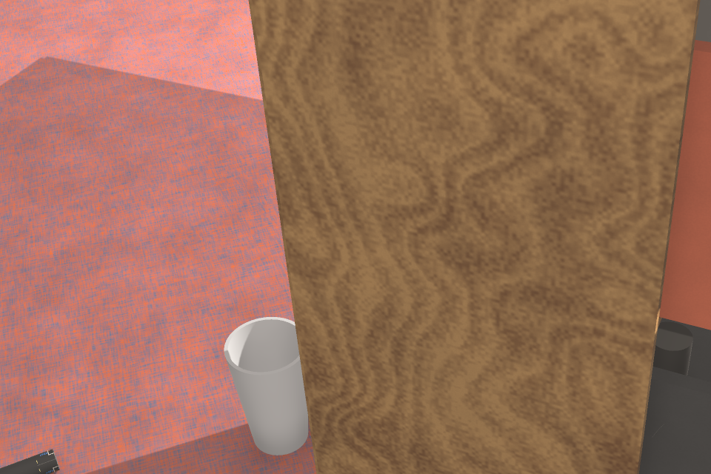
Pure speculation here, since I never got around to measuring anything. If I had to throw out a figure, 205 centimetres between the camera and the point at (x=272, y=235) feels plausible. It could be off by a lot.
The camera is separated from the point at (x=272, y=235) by 112 centimetres.
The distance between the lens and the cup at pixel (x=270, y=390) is 83 centimetres.
